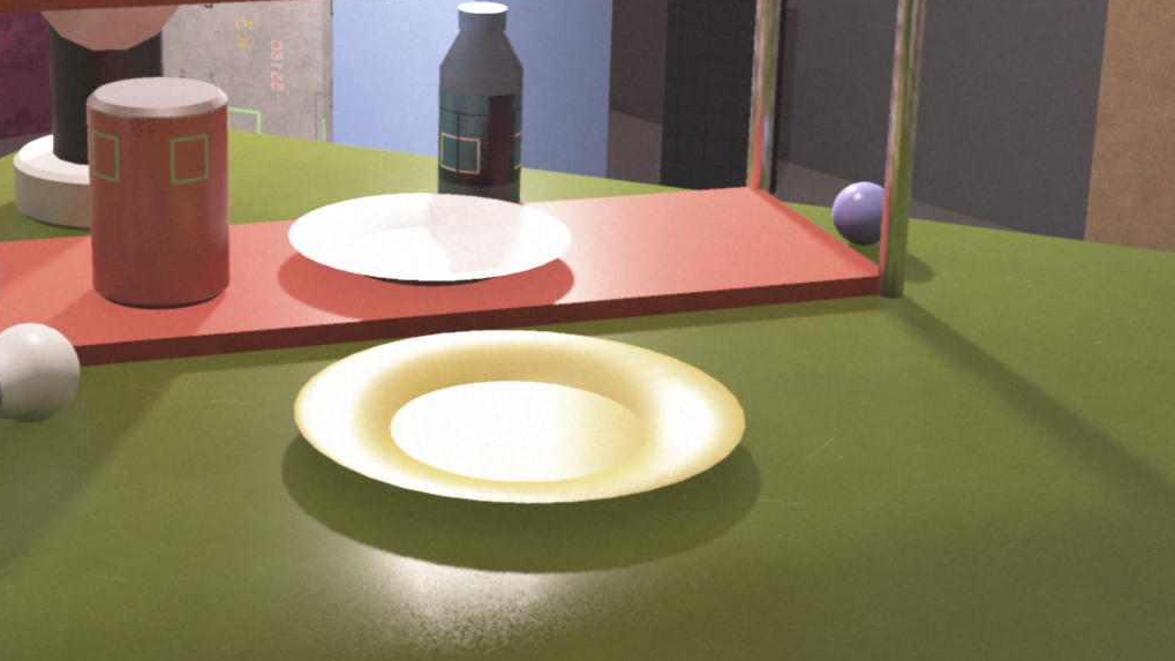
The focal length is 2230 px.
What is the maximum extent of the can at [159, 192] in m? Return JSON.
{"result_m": 0.123}

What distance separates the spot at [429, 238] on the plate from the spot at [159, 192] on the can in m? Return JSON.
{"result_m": 0.195}

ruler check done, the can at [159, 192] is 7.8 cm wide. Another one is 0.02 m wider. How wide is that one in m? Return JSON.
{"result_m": 0.098}

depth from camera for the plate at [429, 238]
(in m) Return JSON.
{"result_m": 1.392}

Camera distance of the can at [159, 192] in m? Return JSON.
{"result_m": 1.247}

